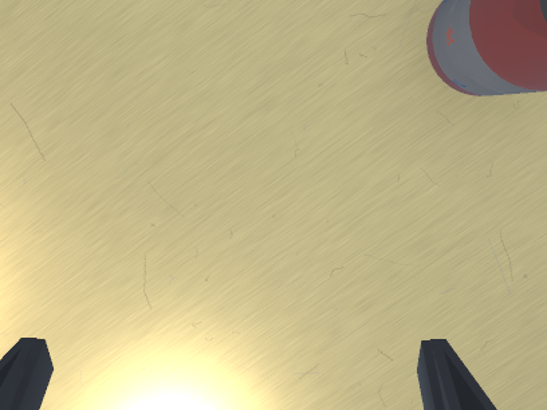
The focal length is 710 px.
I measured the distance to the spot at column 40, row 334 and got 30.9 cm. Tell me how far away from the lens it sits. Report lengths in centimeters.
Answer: 30.9 cm
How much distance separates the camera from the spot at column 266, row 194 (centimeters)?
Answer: 29.5 cm
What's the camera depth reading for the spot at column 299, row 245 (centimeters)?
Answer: 29.7 cm
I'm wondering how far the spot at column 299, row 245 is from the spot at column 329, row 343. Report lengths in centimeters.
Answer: 4.4 cm
